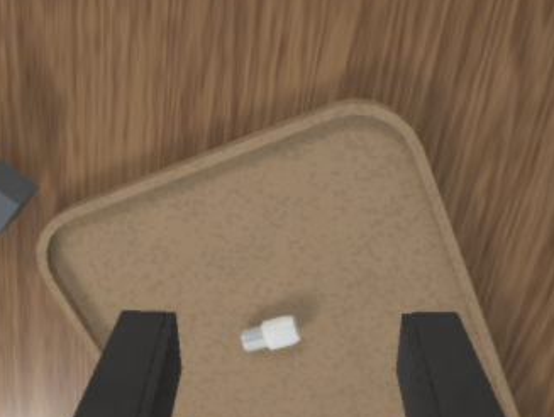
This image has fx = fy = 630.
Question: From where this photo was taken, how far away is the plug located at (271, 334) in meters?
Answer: Roughly 0.38 metres.

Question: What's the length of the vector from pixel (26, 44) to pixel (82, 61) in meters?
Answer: Close to 0.03 metres.

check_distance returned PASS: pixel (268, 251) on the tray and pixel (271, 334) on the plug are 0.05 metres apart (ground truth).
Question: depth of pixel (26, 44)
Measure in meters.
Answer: 0.32 metres.

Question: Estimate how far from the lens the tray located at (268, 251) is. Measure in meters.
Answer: Depth: 0.36 metres.

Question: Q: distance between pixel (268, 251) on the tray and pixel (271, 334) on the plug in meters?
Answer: I get 0.05 metres.

